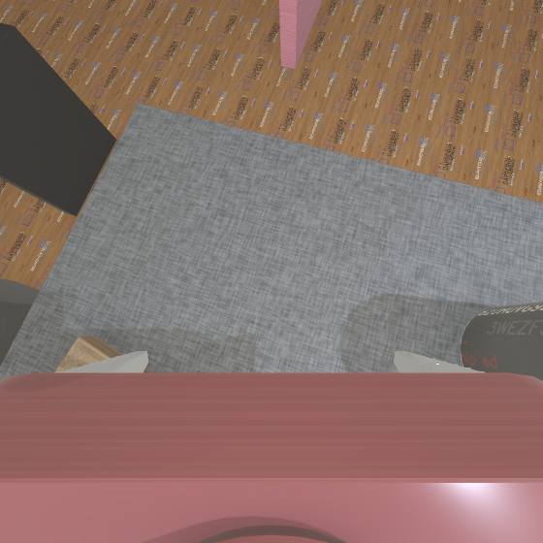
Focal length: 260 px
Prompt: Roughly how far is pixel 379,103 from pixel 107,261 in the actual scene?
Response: approx 1578 mm

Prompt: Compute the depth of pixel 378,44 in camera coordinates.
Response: Estimated at 1431 mm.

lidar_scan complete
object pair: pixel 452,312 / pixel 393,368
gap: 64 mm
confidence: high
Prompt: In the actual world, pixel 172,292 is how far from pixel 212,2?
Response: 2154 mm

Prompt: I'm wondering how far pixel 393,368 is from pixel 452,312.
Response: It's 64 mm.

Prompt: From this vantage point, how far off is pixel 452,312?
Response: That's 201 mm.

